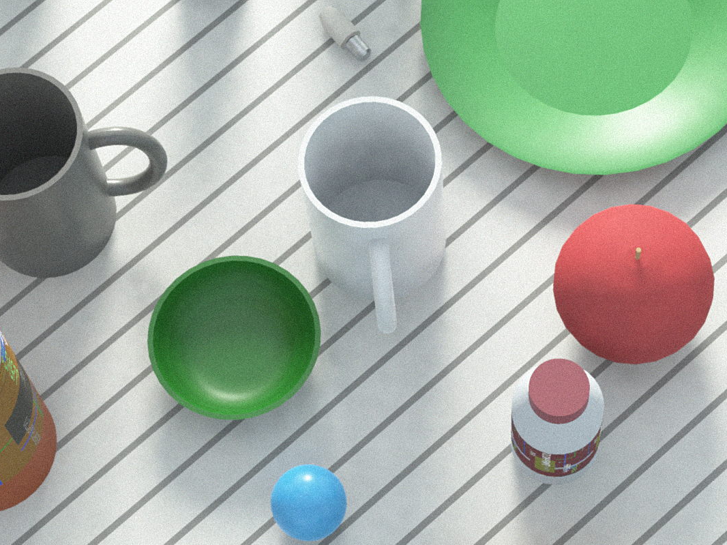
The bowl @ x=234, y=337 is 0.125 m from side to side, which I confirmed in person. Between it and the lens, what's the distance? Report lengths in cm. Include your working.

True span ≈ 12.5 cm (as stated)
Opposite edges: (151, 365), (315, 310)
Span in pixels = √((315 − 151)² + (365 − 310)²) = 173 px
Focal length ≈ 2240 px
Distance = focal length × true span ÷ span in pixels = 2240 × 12.5 ÷ 173 = 161.8 cm
